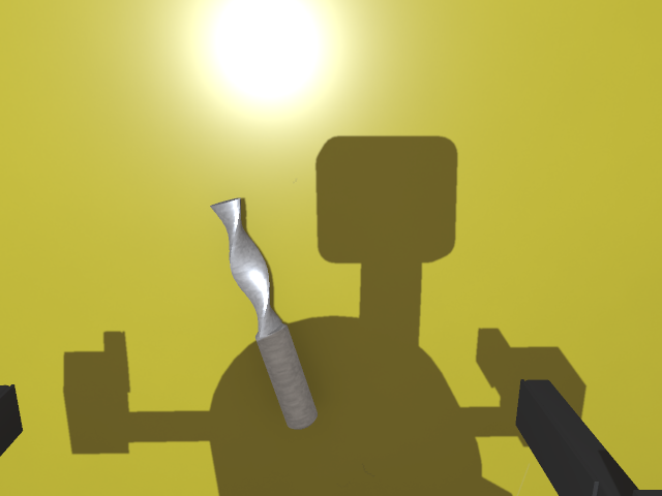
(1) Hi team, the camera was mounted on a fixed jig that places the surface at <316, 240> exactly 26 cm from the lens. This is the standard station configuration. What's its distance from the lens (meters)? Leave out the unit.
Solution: 0.26
